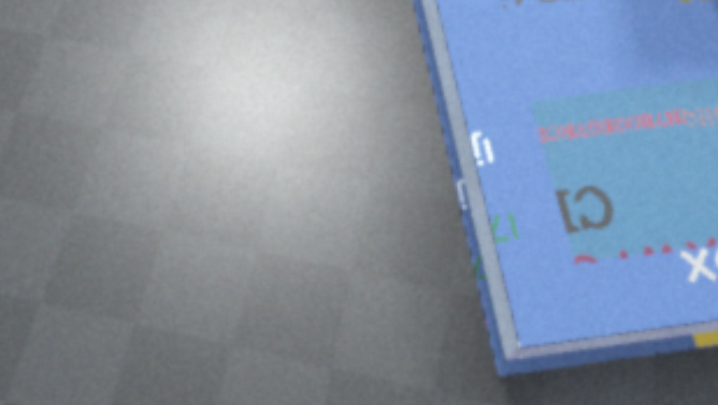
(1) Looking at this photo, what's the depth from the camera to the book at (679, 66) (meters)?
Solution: 0.144 m
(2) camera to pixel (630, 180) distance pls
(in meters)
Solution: 0.136 m
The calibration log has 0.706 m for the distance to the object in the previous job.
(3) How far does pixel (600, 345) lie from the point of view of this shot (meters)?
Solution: 0.144 m
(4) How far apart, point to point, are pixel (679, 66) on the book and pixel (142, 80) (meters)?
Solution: 0.087 m
